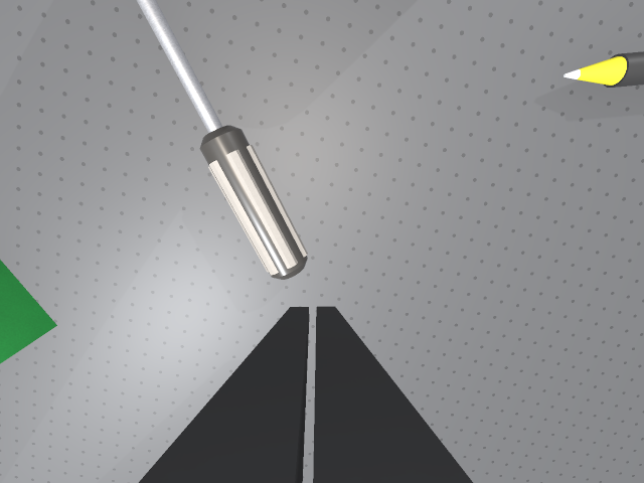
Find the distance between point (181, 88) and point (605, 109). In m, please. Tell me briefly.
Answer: I'd say 0.176 m.
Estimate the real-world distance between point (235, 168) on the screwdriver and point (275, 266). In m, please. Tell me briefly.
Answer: Straight line: 0.041 m.
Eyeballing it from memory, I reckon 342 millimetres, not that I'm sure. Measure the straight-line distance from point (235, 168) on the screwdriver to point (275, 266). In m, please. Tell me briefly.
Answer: approx 0.041 m
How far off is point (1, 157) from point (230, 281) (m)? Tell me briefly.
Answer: 0.108 m or so.
